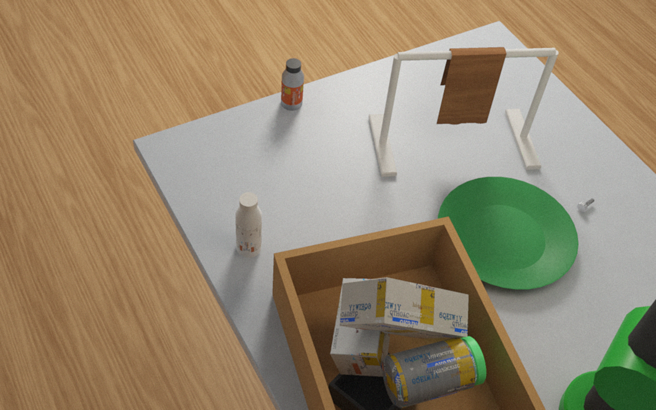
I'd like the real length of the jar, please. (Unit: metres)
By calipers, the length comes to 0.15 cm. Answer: About 0.146 m, going by the photo. Is 0.15 cm a typo?
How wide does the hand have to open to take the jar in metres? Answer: 0.074 m
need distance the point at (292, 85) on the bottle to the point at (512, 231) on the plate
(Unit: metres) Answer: 0.507 m
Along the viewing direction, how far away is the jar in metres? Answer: 1.159 m
